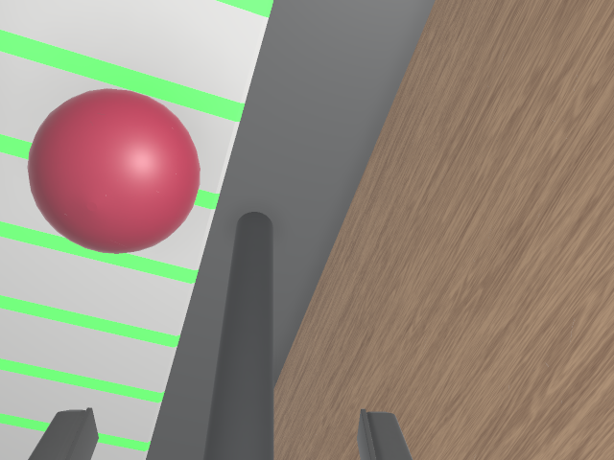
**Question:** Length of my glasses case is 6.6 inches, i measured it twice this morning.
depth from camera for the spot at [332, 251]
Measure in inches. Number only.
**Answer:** 48.1

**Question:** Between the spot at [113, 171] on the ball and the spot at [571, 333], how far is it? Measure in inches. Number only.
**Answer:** 15.9

